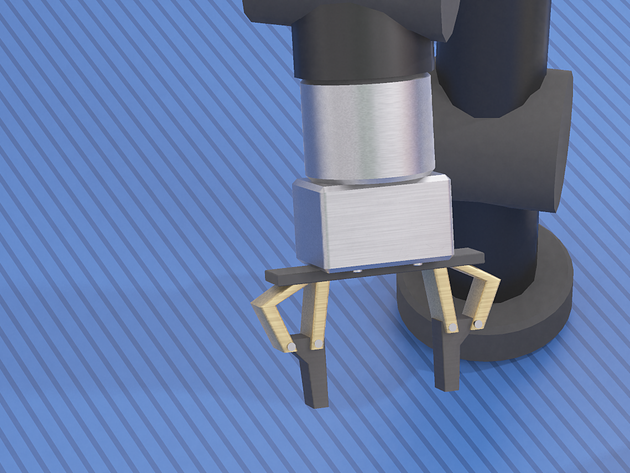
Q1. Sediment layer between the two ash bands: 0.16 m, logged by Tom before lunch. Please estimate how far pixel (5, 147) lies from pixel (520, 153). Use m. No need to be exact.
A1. Around 0.5 m.

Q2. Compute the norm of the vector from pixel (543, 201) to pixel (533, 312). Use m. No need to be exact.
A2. Around 0.1 m.

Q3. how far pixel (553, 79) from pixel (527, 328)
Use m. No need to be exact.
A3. Around 0.2 m.

